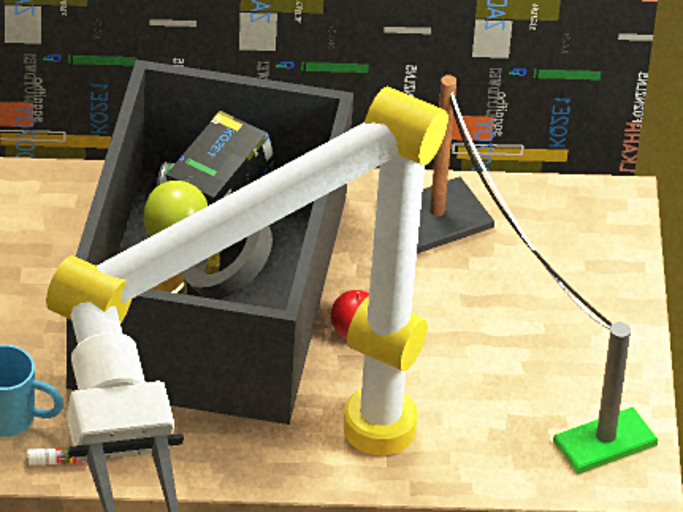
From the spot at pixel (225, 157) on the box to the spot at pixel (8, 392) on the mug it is 1.3 ft.
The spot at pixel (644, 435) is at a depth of 16.2 ft.
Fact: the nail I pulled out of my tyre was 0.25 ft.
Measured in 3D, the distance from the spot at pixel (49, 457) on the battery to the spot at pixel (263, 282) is 1.2 ft.
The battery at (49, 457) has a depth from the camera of 15.9 ft.
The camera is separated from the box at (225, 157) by 16.5 ft.
